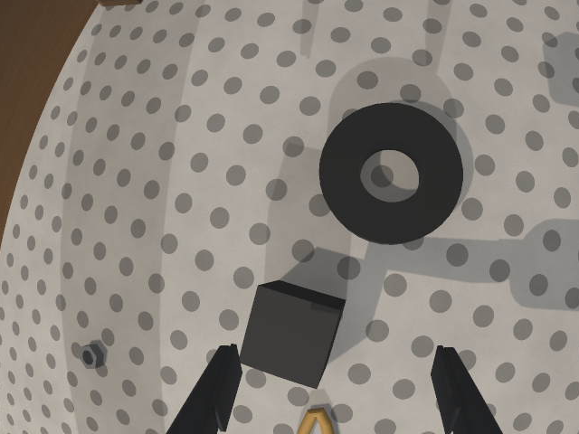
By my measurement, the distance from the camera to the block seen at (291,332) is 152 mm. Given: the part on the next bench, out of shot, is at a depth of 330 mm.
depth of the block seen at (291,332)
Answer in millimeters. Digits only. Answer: 152
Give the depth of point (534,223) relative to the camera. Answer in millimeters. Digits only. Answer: 166
